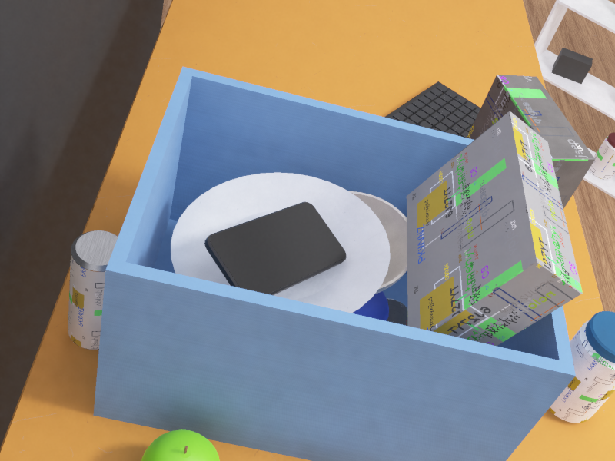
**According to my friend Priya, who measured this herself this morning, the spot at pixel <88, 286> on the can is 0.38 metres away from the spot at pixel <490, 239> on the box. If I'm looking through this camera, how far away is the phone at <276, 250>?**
It's 0.75 metres away.

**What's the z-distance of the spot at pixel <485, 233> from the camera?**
The camera is 0.72 metres from the spot at pixel <485, 233>.

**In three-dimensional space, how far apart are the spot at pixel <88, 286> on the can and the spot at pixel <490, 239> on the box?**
The answer is 0.38 metres.

